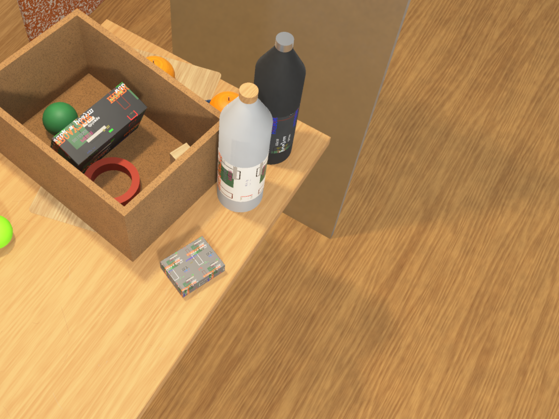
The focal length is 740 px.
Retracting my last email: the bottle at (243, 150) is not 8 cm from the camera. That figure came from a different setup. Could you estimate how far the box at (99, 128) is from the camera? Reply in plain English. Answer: The box at (99, 128) sits about 133.2 cm away.
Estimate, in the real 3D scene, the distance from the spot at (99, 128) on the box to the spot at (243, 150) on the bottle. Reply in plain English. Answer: 29.2 cm or so.
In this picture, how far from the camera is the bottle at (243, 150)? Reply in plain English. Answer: Approximately 121.8 cm.
